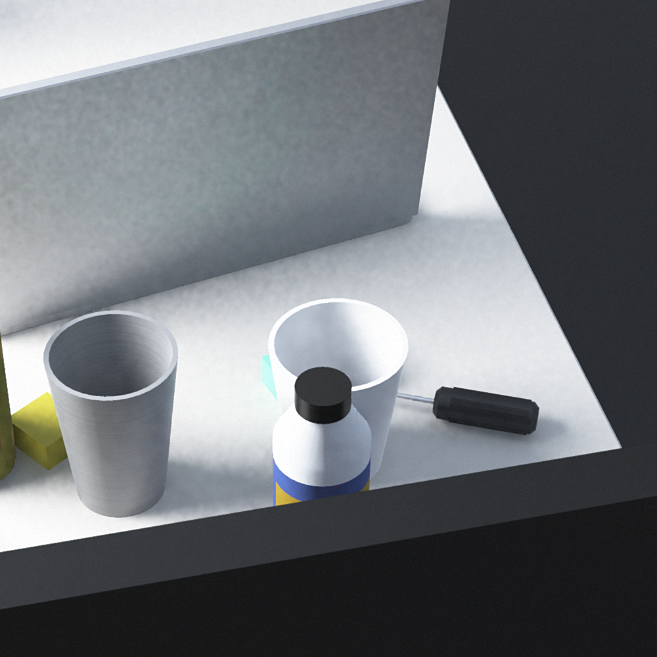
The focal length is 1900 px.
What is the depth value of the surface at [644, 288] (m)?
Approx. 2.551 m.
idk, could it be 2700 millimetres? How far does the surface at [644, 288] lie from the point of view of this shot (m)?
Approx. 2.551 m.
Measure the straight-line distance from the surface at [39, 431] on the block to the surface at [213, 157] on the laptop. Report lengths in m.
Approx. 0.197 m.
